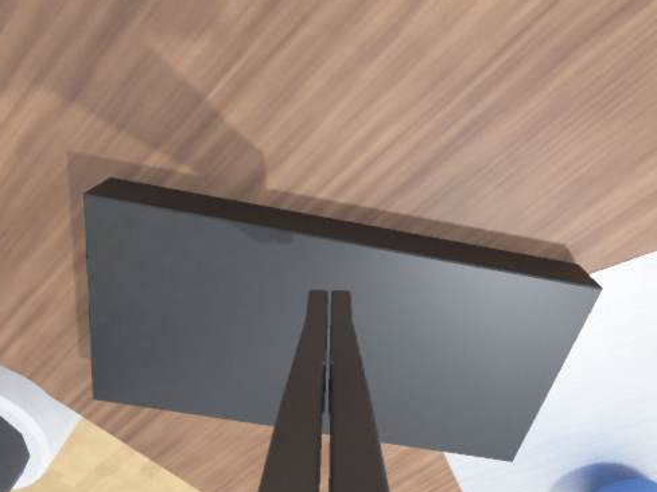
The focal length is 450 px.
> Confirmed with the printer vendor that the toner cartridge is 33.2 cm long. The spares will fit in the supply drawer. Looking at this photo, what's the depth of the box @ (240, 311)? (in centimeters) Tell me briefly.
About 21.9 centimetres from the camera.
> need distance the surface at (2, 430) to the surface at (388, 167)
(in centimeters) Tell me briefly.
~26 centimetres
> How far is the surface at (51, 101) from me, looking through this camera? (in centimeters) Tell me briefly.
20.6 centimetres, roughly.
